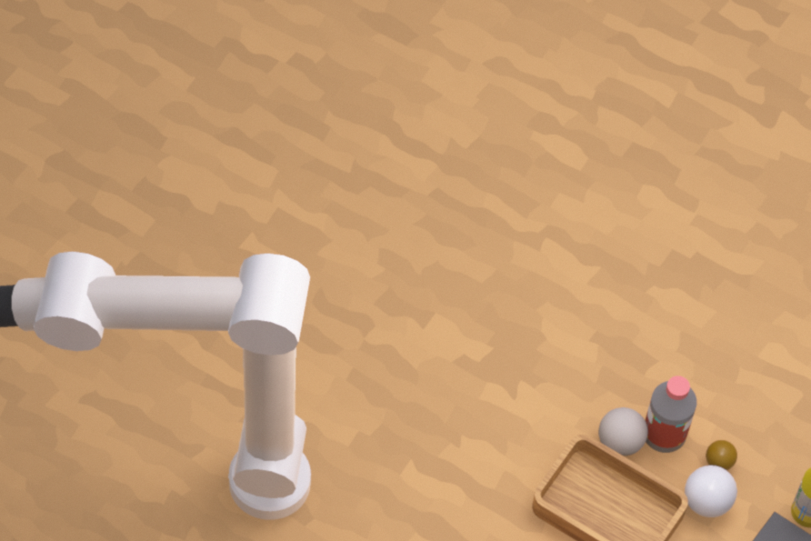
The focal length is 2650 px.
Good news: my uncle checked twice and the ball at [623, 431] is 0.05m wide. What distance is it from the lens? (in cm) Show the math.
Actual span = 5.0 cm (as stated)
Opposite edges: (602, 417), (644, 442)
Span in the image = √((644 − 602)² + (442 − 417)²) = 49 px
Distance = focal length × actual span / span in the image = 2650 × 5.0 / 49 = 270.4 cm
